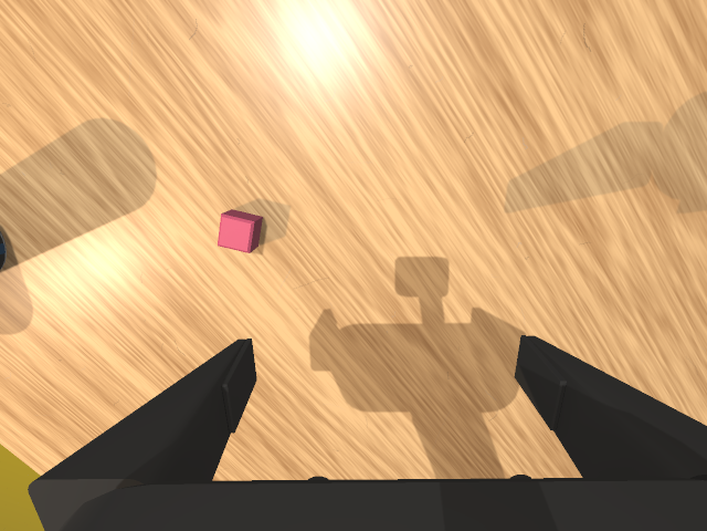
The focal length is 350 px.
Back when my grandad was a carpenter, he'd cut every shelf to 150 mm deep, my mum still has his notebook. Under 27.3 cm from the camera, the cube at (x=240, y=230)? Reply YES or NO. YES.
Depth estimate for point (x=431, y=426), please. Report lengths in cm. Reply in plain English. Roughly 28.3 cm from the viewpoint.
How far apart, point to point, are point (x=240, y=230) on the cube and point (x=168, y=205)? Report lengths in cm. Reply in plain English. Just about 6.1 cm.
